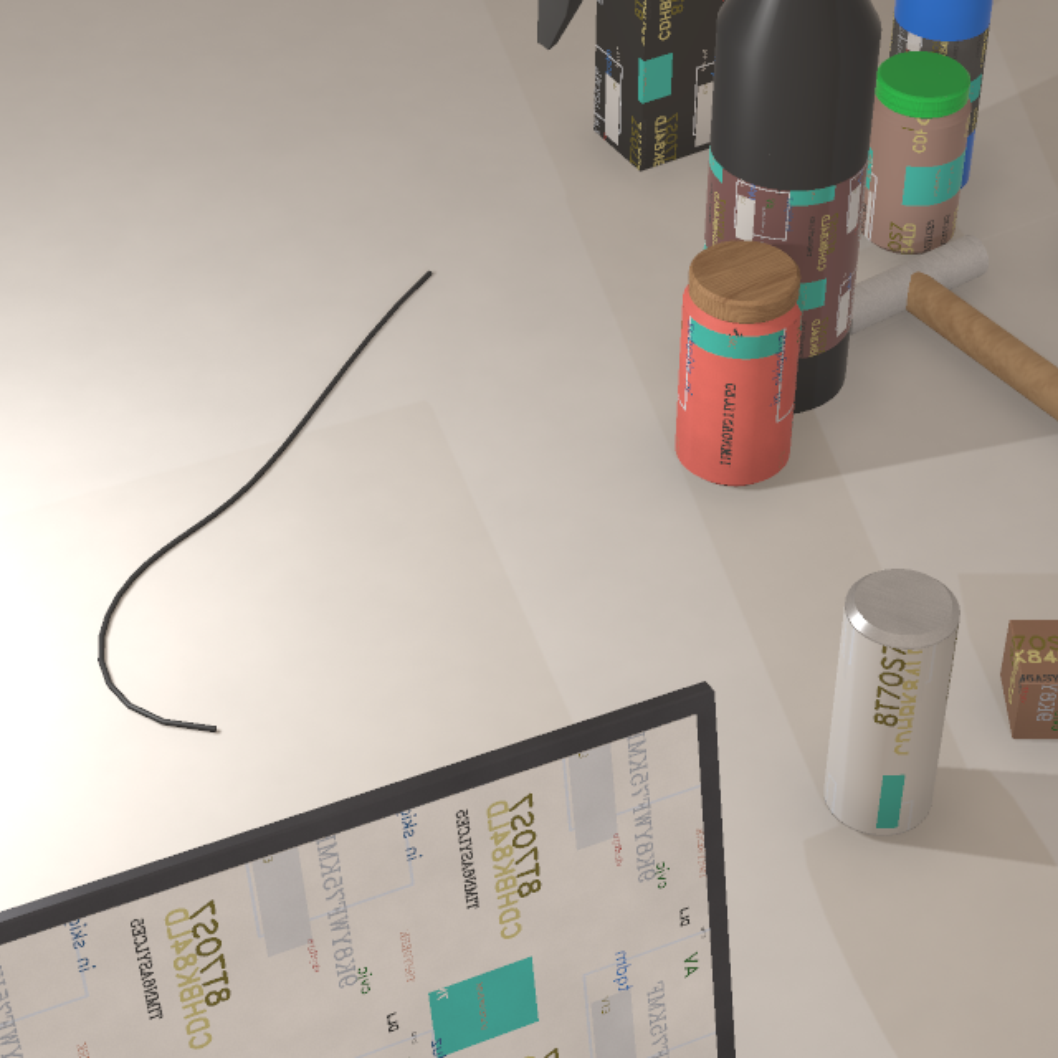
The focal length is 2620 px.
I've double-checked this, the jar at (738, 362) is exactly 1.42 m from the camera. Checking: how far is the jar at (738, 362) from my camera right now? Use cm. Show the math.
Depth = 142.0 cm (your figure)
So the depth is 142.0 cm.
